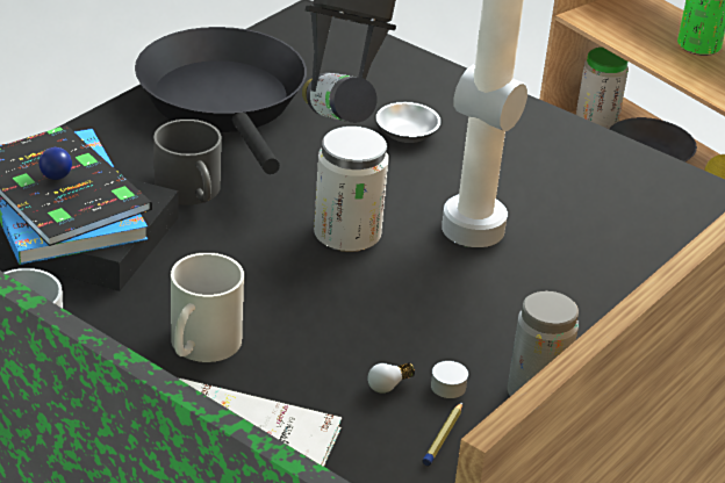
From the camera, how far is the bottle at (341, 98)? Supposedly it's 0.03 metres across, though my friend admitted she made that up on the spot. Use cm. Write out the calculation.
Actual size ≈ 4.3 cm
Endpoints: (335, 118), (343, 74)
Size in pixels = √((343 - 335)² + (118 - 74)²) = 45 px
Focal length ≈ 1680 px
Distance = focal length × actual size / size in pixels = 1680 × 4.3 / 45 = 160.5 cm
